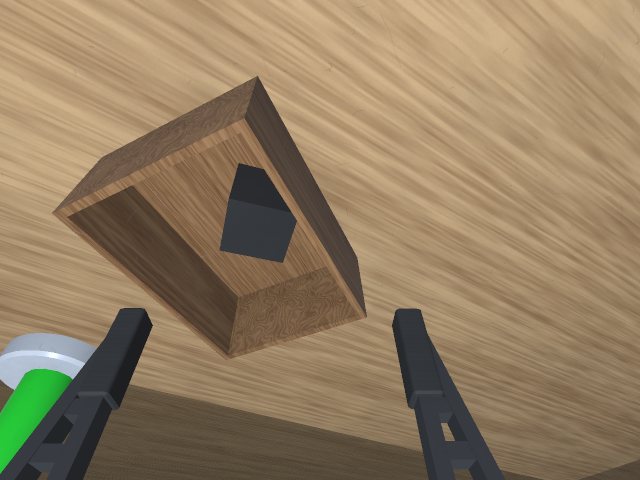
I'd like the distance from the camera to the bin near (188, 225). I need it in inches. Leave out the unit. 9.5
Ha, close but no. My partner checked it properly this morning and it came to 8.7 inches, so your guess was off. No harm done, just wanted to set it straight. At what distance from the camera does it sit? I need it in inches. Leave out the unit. 8.7
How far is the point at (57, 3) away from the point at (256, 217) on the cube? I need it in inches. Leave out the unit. 4.7
